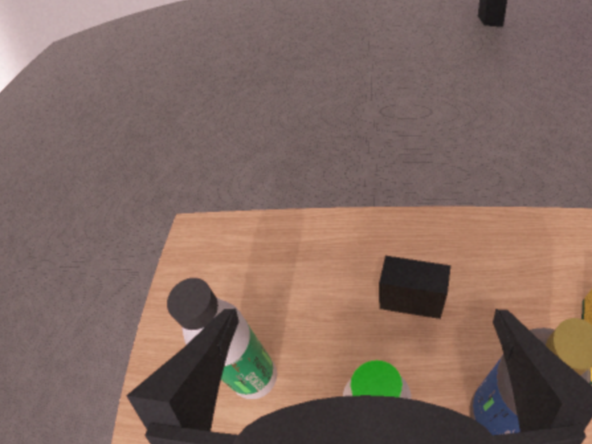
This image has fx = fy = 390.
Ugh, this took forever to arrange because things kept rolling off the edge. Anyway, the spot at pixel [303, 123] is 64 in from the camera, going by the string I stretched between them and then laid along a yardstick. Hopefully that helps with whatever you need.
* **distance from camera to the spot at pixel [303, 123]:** 64 in.
